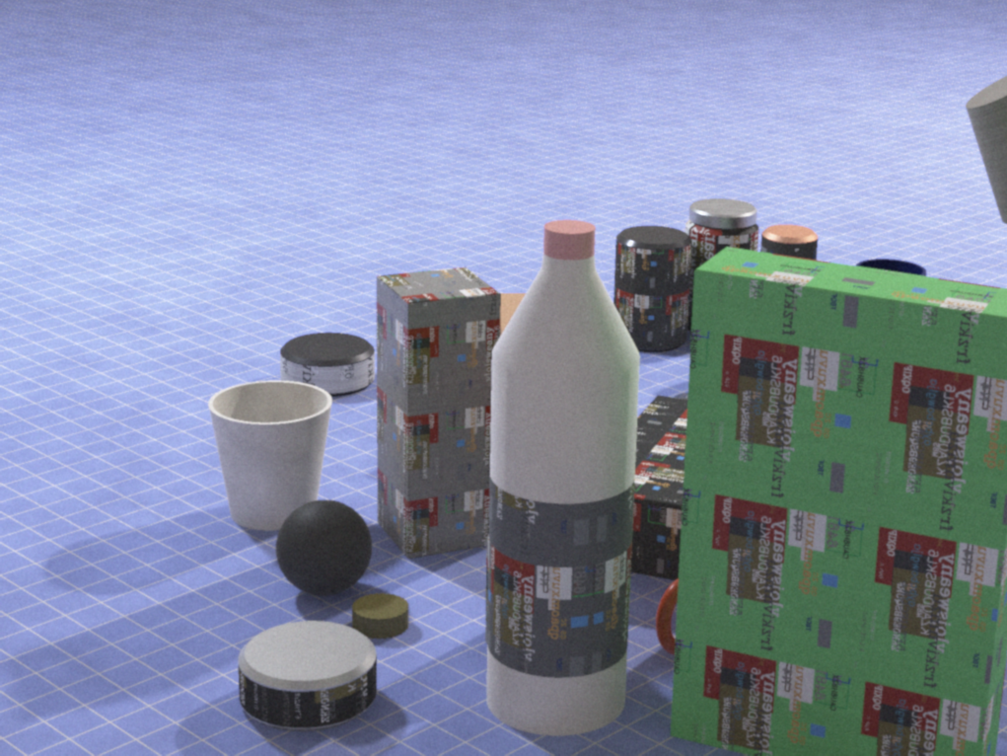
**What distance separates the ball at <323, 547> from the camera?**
127 cm.

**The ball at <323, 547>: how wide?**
7 cm.

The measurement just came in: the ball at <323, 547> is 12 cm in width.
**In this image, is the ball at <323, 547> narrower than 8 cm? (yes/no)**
No.

